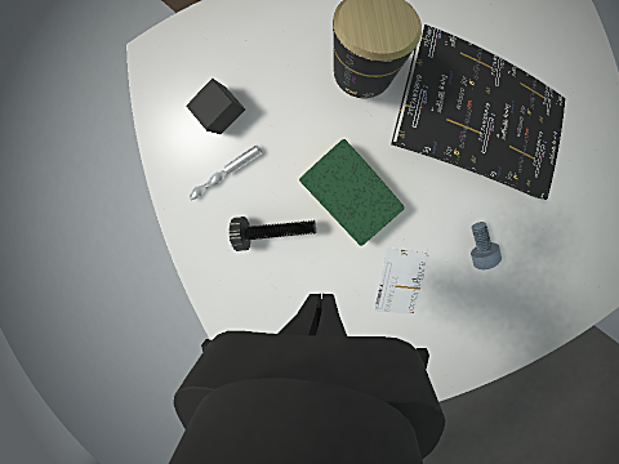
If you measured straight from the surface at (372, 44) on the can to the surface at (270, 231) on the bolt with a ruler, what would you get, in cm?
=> Approximately 20.6 cm.
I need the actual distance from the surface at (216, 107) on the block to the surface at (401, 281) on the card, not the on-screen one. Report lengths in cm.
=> It's about 29.2 cm.
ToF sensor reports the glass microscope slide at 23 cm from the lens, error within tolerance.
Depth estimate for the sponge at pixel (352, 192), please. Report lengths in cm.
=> Roughly 26.8 cm.
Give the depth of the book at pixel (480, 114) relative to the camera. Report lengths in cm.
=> Close to 23.6 cm.
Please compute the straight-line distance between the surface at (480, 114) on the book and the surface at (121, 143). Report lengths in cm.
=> Around 135.8 cm.
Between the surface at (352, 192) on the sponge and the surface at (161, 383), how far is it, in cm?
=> I'd say 175.8 cm.
